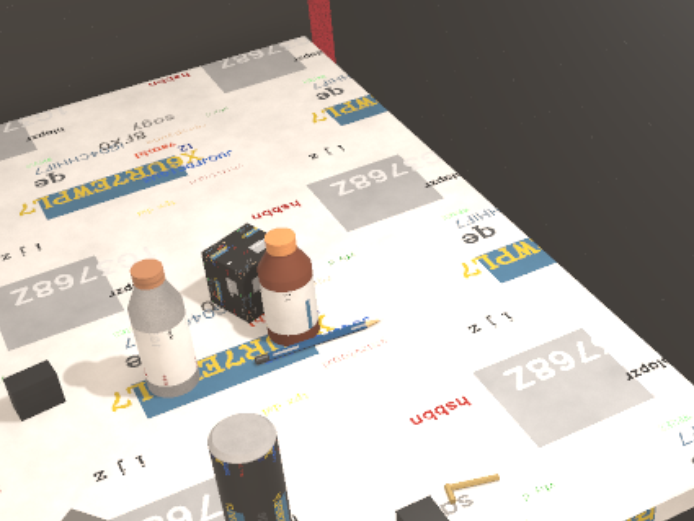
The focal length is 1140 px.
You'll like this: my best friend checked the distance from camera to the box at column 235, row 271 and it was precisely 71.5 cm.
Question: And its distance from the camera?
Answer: 71.5 cm.

